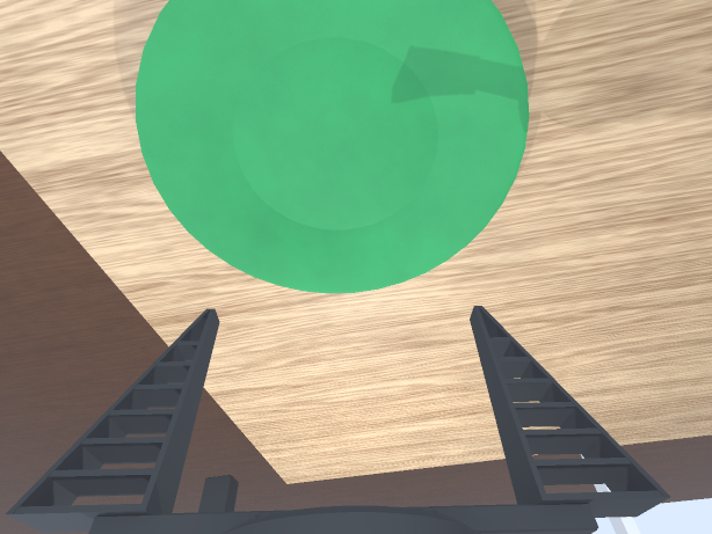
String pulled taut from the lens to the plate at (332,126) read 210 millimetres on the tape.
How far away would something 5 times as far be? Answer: 1050 millimetres
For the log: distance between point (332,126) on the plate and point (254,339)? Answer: approx. 201 millimetres
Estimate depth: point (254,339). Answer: approx. 338 millimetres
